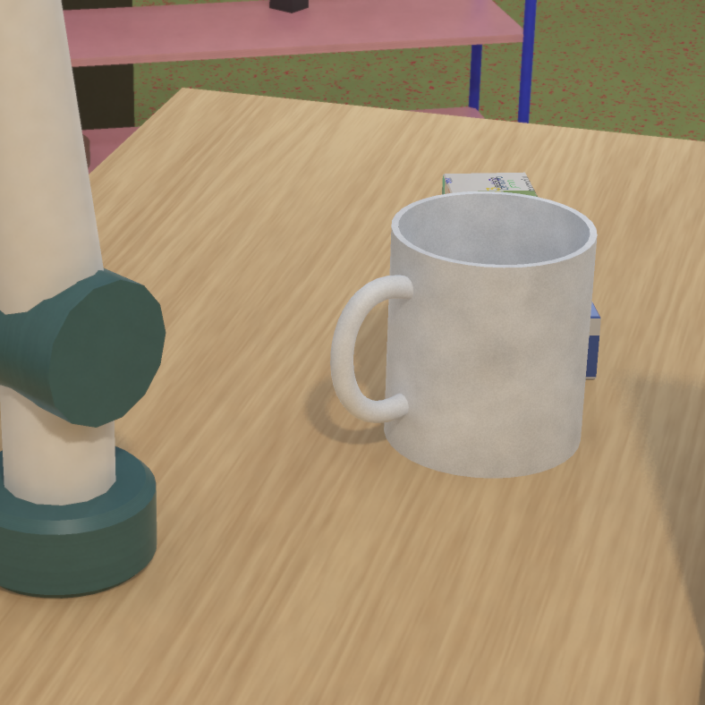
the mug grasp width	4.4 inches
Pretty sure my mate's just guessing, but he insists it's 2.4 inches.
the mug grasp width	4.4 inches
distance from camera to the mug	35.5 inches
